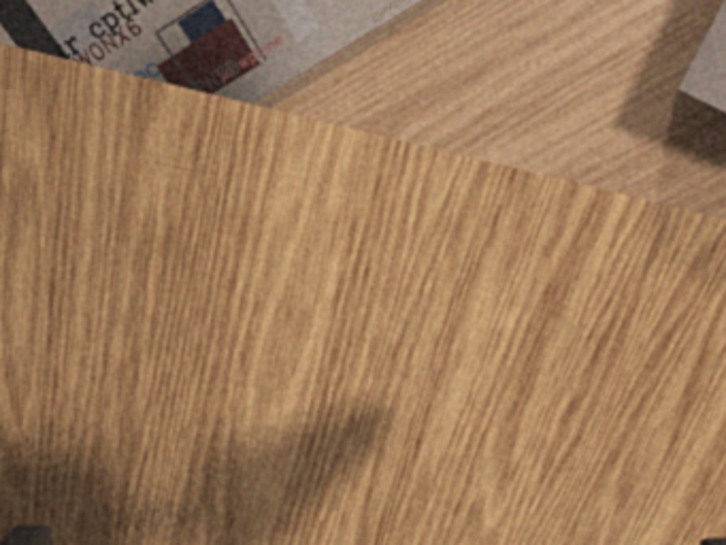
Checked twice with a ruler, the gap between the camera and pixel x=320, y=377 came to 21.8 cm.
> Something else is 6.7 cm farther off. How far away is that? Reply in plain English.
It works out to 28.5 cm.
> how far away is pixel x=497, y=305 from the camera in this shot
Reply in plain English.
The depth is 21.1 cm.
